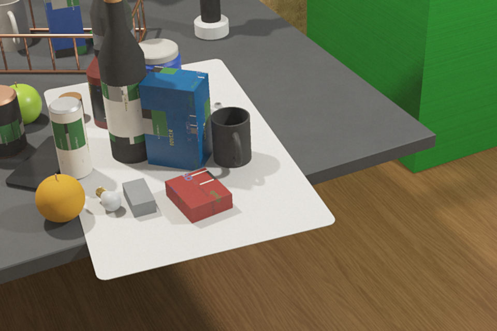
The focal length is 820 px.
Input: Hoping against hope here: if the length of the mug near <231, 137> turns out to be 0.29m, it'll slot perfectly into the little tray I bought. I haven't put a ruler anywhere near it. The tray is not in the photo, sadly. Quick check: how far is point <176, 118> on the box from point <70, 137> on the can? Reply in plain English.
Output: I'd say 0.17m.
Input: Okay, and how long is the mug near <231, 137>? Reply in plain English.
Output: around 0.11m
